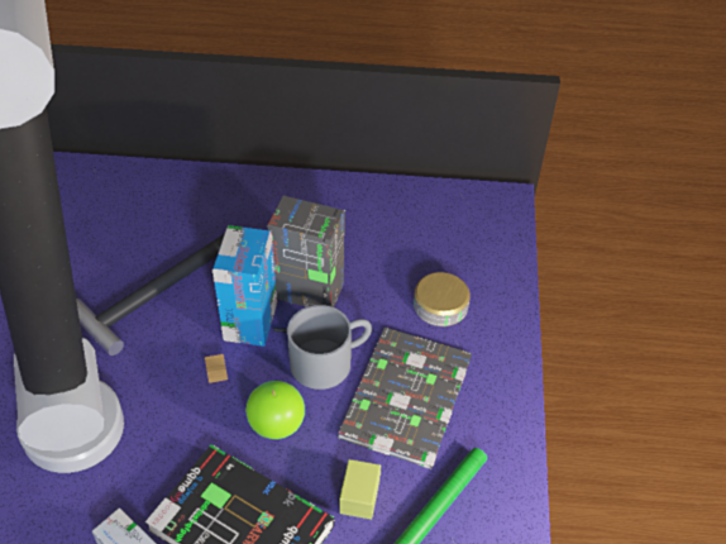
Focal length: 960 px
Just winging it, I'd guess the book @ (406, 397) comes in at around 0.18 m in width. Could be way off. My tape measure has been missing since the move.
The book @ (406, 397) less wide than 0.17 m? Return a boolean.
True

